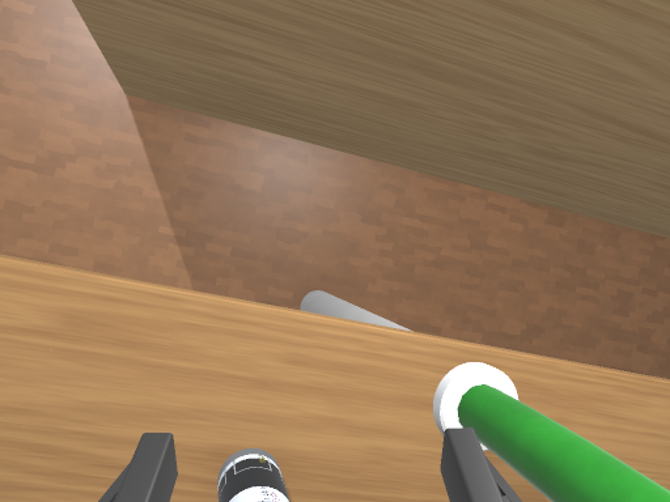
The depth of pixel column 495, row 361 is 56.4cm.
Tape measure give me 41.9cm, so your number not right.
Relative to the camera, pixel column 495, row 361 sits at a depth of 41.9cm.
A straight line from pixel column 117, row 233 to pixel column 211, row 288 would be 18.7cm long.
